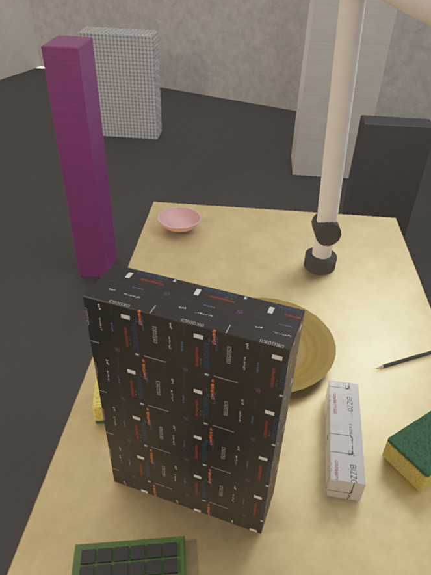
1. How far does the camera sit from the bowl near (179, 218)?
Approx. 1252 mm
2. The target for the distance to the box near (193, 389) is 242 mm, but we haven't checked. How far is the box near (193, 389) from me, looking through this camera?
Approx. 518 mm
